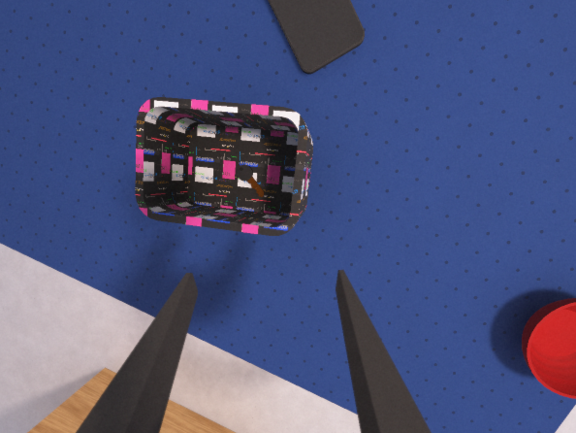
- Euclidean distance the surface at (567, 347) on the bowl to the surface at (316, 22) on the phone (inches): 17.1
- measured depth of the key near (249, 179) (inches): 12.3
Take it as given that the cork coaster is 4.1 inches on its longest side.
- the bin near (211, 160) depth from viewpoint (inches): 12.6
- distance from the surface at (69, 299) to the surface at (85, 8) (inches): 52.2
